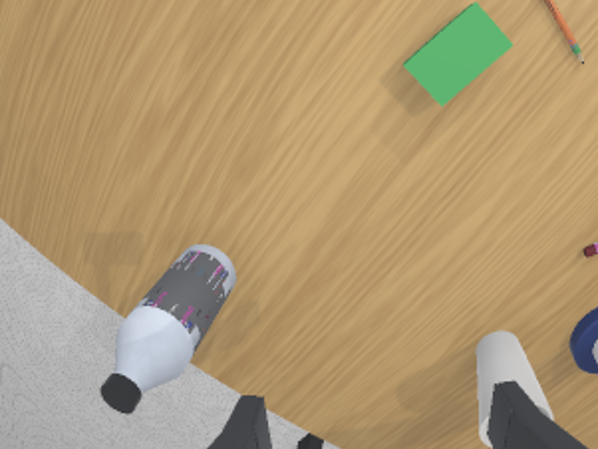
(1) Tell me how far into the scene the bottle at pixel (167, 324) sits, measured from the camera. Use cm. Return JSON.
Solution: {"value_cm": 32.1}
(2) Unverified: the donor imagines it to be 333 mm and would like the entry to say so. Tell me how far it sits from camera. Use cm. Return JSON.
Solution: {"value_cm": 32.1}
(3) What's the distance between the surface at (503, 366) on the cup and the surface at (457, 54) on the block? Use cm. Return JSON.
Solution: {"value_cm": 27.6}
